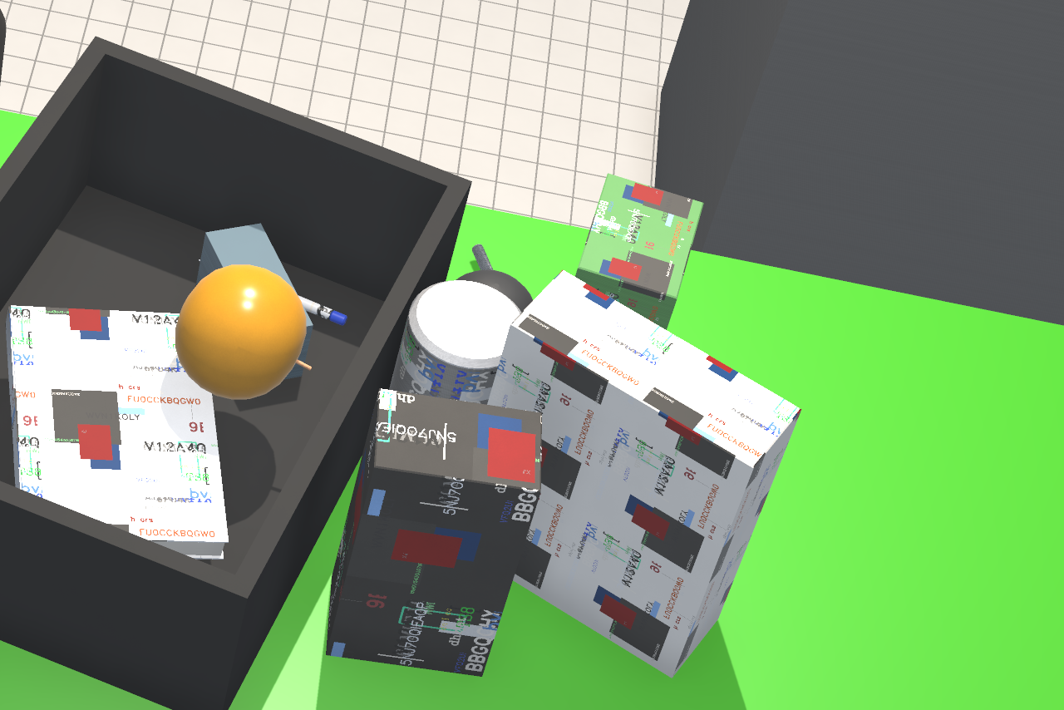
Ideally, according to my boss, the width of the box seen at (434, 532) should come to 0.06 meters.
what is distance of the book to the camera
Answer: 1.87 meters
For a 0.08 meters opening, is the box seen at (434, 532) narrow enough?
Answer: no
